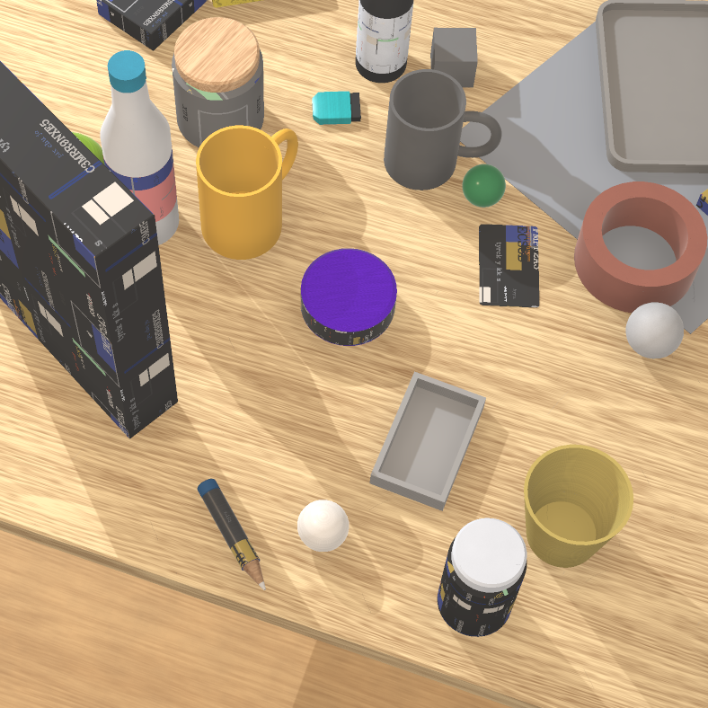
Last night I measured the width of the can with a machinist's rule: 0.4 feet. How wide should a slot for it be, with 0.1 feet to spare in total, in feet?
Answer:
0.5
